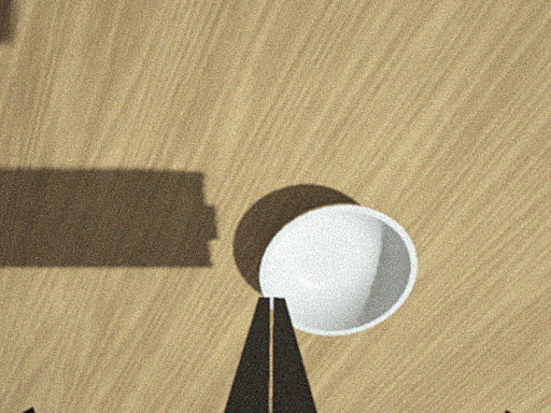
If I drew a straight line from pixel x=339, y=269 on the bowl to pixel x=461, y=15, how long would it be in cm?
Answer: It comes to 13.5 centimeters.
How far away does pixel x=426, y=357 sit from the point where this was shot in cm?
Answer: The camera is 23.6 centimeters from pixel x=426, y=357.
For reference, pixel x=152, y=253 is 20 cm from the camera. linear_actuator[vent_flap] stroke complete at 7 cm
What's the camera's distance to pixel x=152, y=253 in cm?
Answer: Depth: 20 centimeters.
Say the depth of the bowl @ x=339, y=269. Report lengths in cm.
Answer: 20.2 centimeters from the camera.
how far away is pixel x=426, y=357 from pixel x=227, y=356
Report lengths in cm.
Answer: 13.6 centimeters
